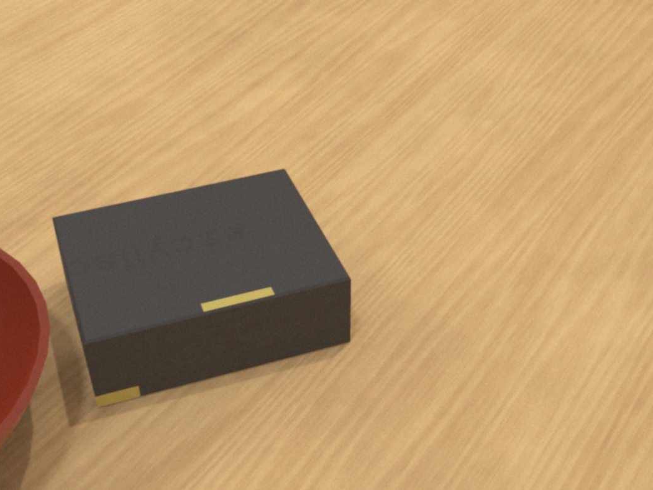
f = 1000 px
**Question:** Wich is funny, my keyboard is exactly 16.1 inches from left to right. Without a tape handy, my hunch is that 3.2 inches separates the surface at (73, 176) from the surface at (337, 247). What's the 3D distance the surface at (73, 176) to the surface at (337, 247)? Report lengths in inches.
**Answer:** About 4.9 inches.

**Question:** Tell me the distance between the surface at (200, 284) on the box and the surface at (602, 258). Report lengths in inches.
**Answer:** Around 6.2 inches.

